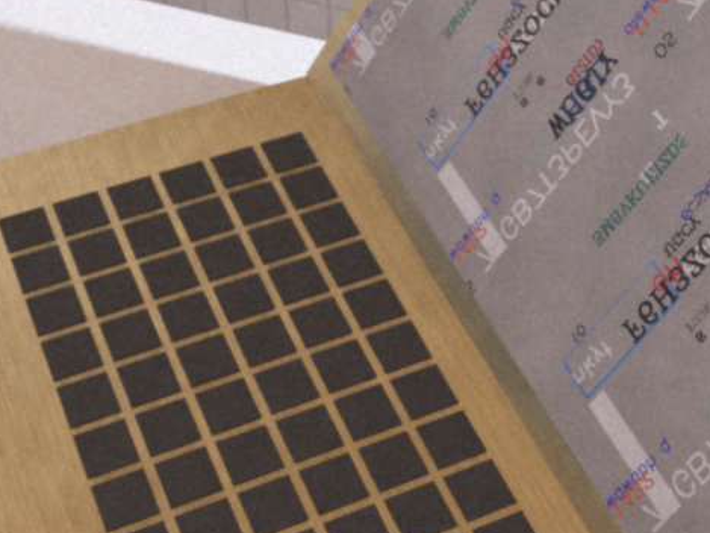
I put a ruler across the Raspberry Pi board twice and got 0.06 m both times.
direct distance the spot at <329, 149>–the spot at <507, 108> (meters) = 0.08
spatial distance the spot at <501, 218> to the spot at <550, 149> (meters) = 0.03
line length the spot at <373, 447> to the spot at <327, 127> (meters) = 0.14
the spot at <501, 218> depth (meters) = 0.41
